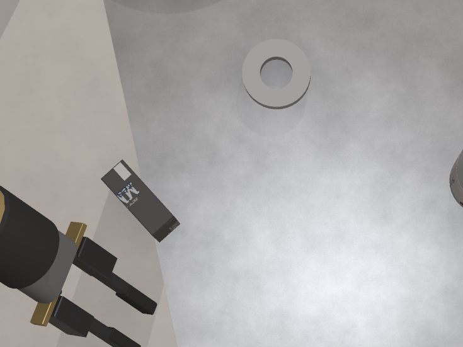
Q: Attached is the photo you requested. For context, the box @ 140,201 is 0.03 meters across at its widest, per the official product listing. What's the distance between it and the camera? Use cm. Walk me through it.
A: True size = 3.0 cm (your figure)
Edges: (130, 210), (151, 191)
Size in the image = sqrt((151 - 130)^2 + (210 - 191)^2) = 28 px
Focal length ≈ 2130 px
Distance from the camera = focal length * true size / size in the image = 2130 * 3.0 / 28 = 228.2 cm
